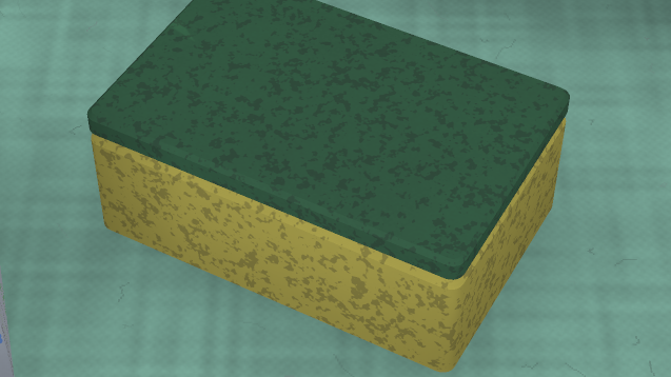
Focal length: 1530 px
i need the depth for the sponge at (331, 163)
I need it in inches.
around 12 in
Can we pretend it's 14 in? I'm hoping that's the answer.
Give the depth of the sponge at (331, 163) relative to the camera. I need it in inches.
around 12 in
